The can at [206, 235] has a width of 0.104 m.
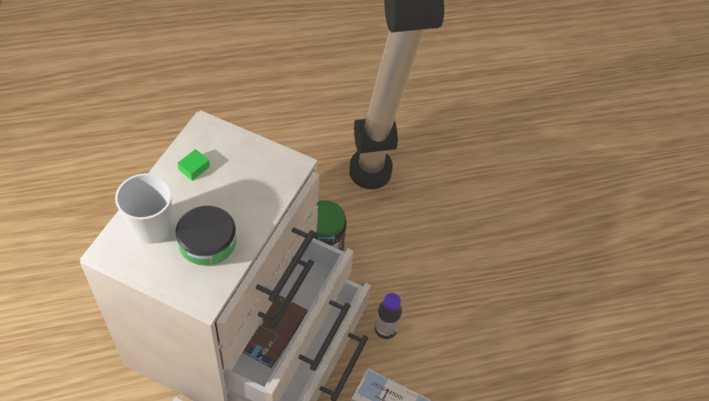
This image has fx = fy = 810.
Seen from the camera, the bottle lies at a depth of 1.789 m.
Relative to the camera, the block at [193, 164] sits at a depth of 1.529 m.
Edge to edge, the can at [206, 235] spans 0.104 m.
